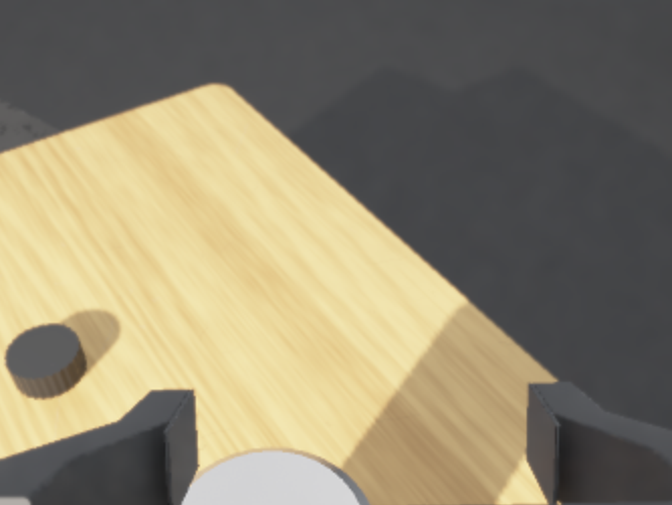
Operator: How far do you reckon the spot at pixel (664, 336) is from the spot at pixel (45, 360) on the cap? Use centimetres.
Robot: 150.5 cm
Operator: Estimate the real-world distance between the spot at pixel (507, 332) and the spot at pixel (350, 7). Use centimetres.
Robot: ~157.7 cm
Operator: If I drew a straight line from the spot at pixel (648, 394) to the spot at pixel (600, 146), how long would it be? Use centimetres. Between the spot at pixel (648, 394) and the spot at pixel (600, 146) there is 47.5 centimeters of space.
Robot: No need to estimate: it's 47.5 cm.
